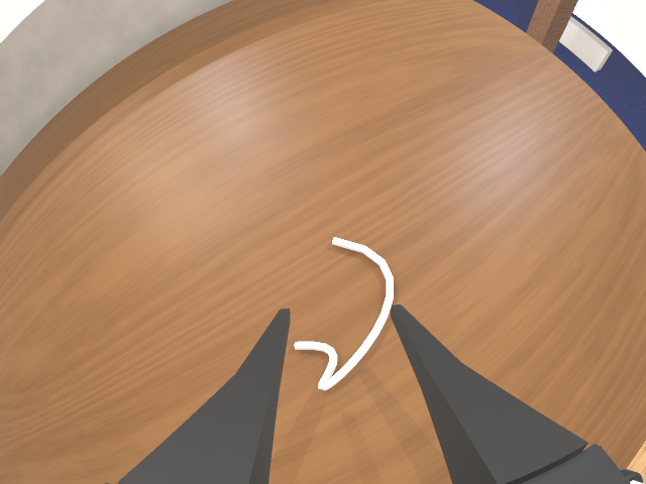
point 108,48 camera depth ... 13.2 inches.
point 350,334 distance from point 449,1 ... 21.5 inches.
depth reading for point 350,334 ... 7.6 inches.
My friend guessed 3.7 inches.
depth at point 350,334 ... 7.6 inches.
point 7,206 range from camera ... 11.5 inches.
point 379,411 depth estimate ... 6.7 inches.
